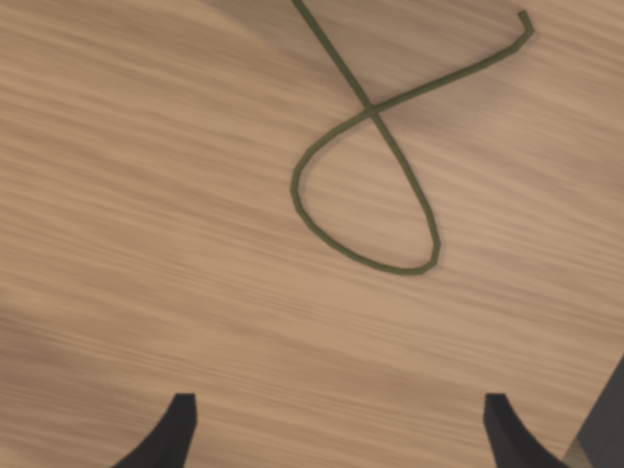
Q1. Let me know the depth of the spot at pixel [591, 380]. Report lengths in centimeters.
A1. 34 cm.

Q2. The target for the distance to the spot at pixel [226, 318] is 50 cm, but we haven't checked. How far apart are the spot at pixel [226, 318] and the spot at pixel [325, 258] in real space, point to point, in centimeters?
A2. 6.3 cm.

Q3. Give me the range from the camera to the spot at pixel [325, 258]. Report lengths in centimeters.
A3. 31.6 cm.

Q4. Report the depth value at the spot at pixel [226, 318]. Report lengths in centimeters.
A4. 33 cm.

